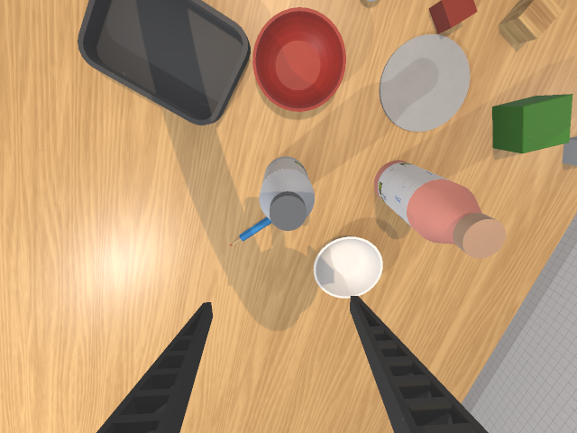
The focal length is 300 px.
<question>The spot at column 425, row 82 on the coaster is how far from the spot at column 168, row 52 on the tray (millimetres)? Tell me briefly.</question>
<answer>They're about 278 mm apart.</answer>
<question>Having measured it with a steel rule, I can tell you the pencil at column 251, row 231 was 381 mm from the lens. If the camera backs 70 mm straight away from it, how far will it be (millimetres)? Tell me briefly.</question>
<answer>It works out to 451 mm.</answer>
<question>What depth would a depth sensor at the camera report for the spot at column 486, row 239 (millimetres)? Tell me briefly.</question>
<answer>211 mm from the camera.</answer>
